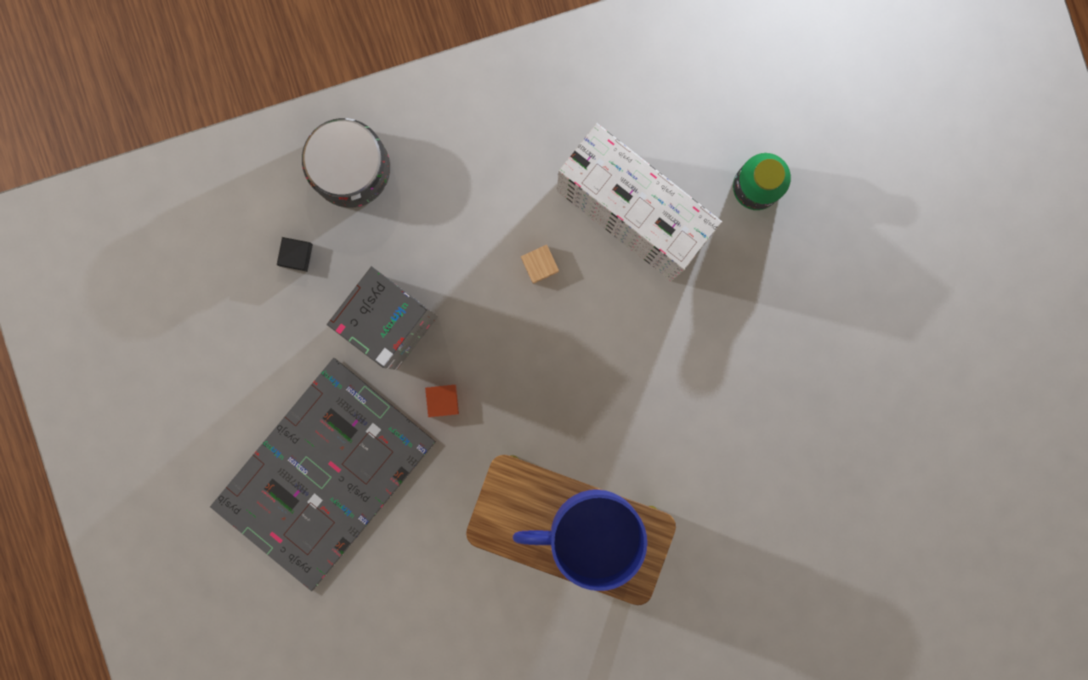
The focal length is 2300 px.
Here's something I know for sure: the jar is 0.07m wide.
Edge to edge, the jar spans 0.07m.
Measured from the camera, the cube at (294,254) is 1.72m away.
